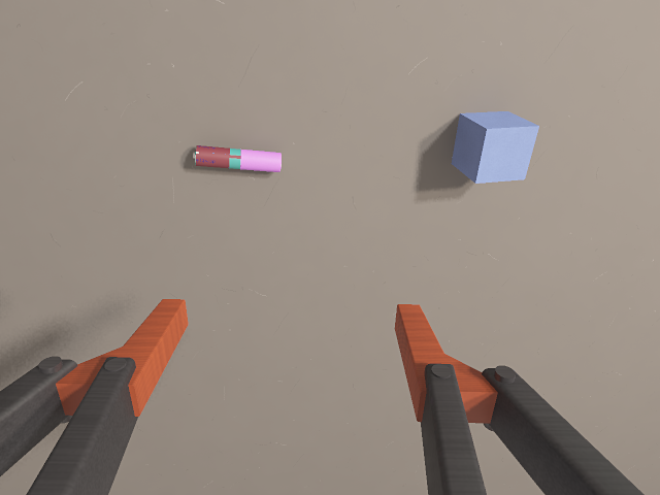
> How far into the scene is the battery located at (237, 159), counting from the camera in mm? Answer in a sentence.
That's 220 mm.
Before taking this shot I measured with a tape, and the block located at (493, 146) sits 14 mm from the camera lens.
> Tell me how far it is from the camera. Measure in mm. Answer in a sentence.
14 mm can't be right. It looks like about 224 mm.
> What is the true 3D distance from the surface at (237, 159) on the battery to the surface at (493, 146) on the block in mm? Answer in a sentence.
It's about 134 mm.
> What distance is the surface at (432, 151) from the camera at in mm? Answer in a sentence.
It's roughly 252 mm from the lens.
